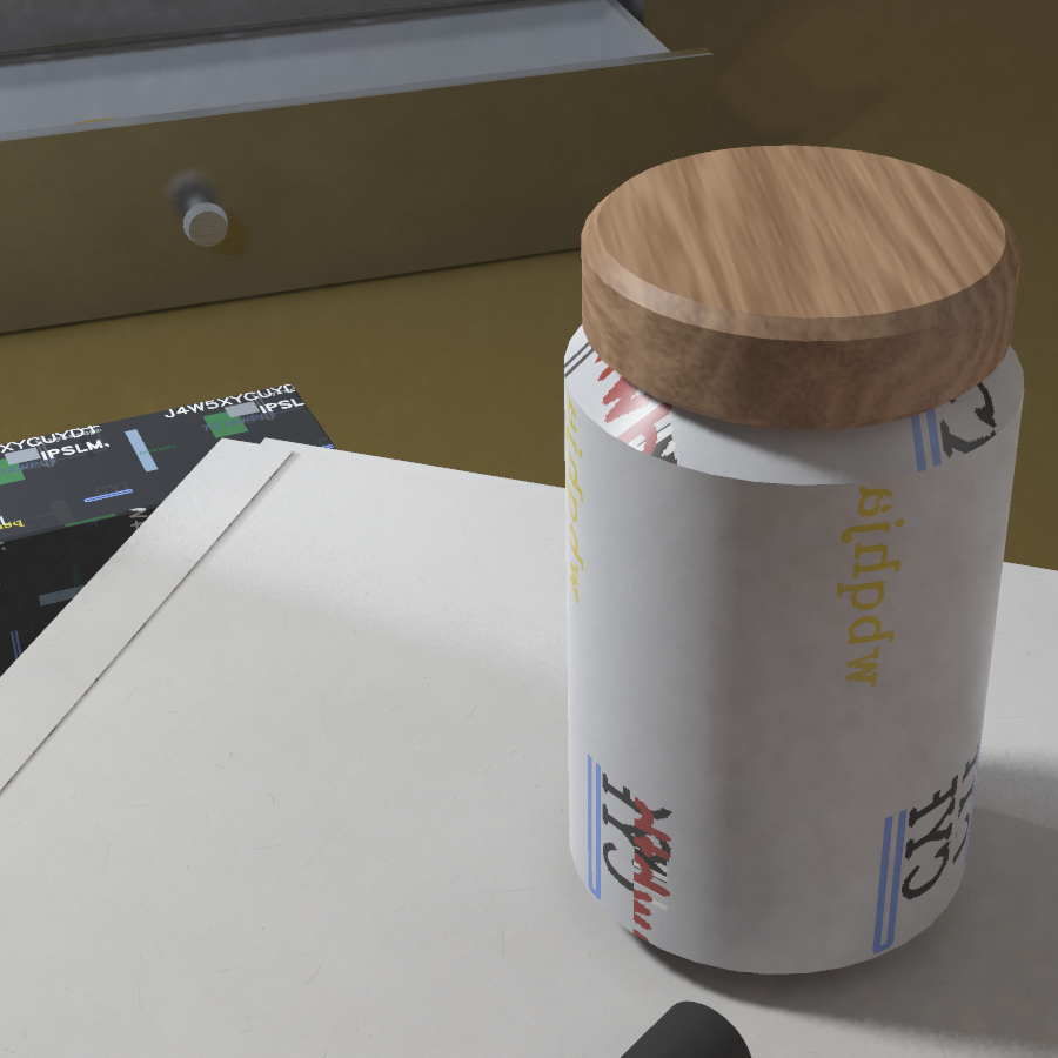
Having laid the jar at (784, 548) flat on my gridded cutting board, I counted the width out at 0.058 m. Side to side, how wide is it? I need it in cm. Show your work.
Physical span ≈ 5.8 cm (as stated)
No estimate is needed, so the answer is 5.8 cm.
